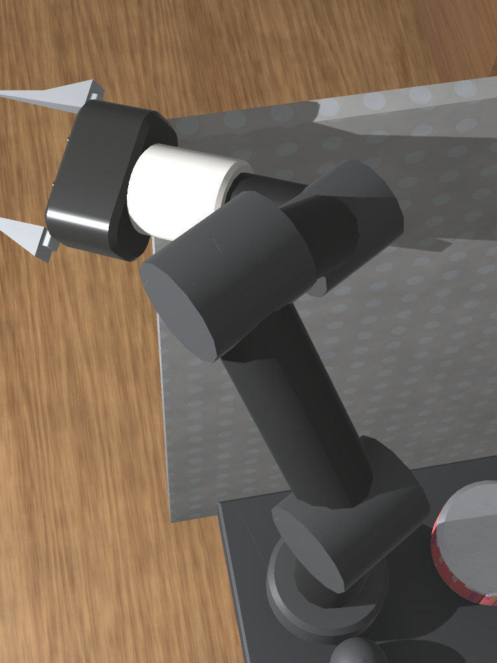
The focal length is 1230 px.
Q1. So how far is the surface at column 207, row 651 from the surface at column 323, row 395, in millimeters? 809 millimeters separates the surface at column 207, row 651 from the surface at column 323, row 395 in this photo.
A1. From the surface at column 207, row 651 to the surface at column 323, row 395 it is 809 millimeters.

